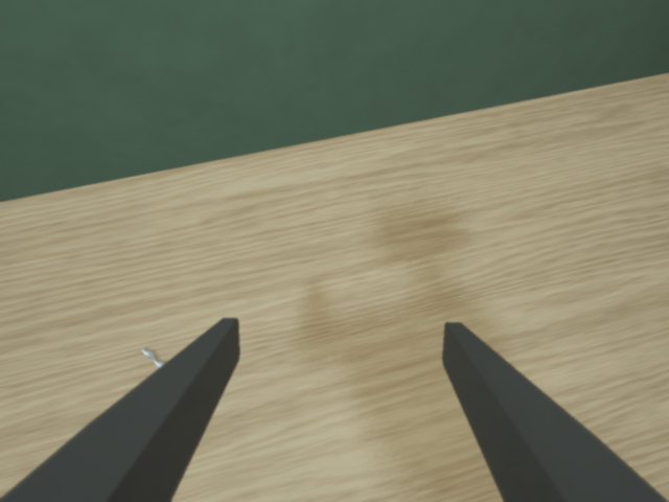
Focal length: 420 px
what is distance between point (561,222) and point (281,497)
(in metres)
0.25m
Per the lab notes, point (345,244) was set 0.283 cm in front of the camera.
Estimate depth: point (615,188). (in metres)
0.308m
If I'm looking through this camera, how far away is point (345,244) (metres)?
It looks closer to 0.283m, so I'd double-check that 0.283 cm.
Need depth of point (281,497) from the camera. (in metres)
0.215m
